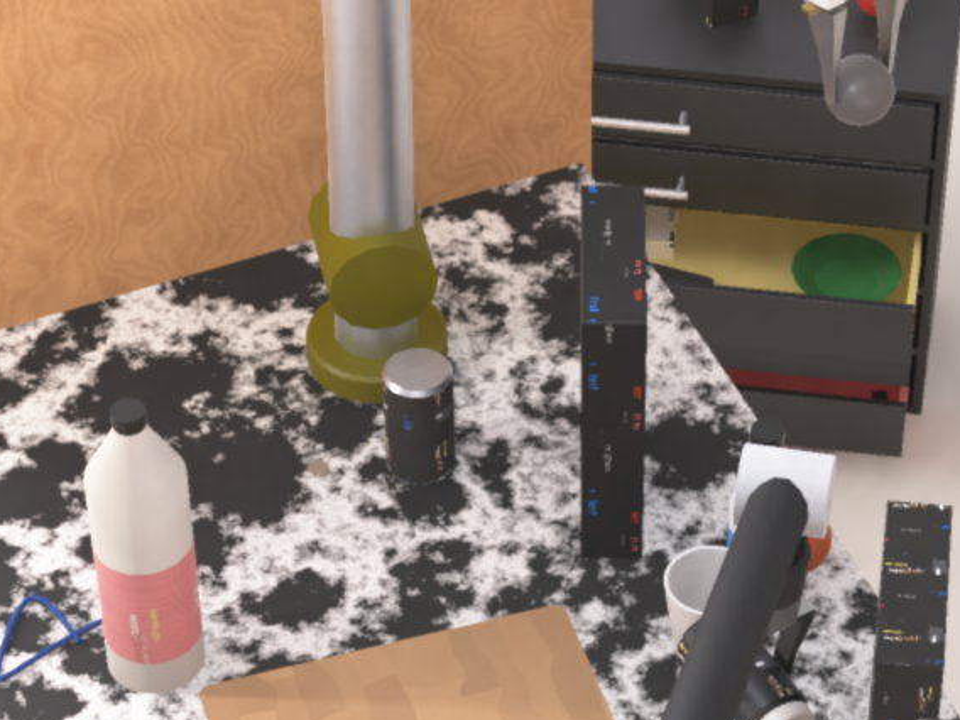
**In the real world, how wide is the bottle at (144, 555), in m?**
0.09 m

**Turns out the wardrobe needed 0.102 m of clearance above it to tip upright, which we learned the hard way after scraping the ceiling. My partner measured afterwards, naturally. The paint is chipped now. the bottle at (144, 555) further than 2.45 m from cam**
yes

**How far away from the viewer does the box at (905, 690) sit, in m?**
3.02 m

